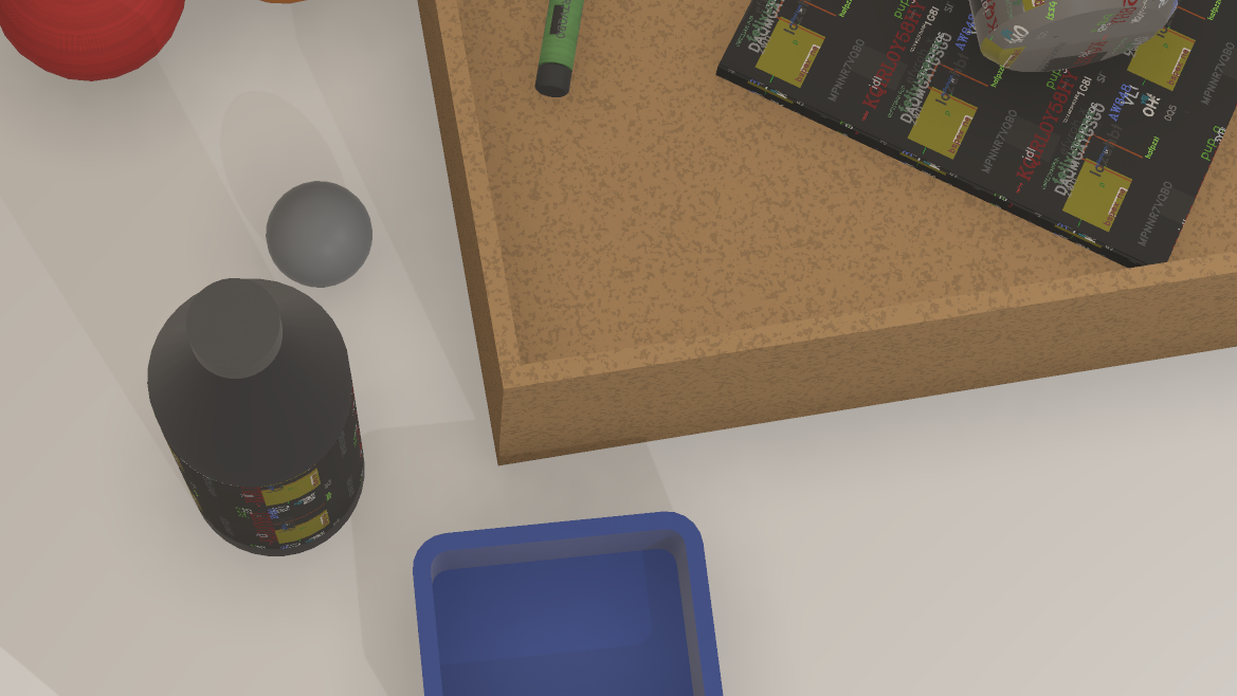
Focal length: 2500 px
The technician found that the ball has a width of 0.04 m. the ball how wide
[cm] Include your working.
Physical size: about 4.0 cm (from the question)
Answer: 4.0 cm
